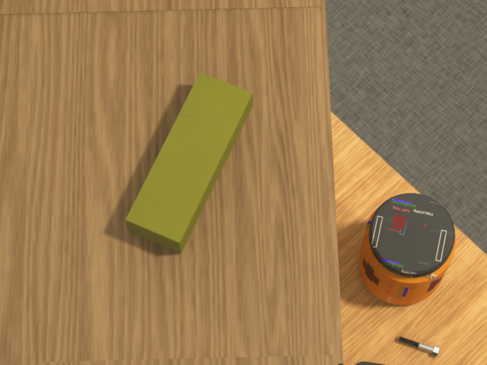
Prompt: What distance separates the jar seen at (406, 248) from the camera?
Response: around 1172 mm

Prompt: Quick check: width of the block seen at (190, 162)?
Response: around 43 mm

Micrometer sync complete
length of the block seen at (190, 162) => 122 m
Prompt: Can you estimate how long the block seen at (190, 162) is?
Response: It looks closer to 122 mm, so I'd double-check that 122 m.

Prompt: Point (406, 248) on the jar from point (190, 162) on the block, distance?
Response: around 345 mm

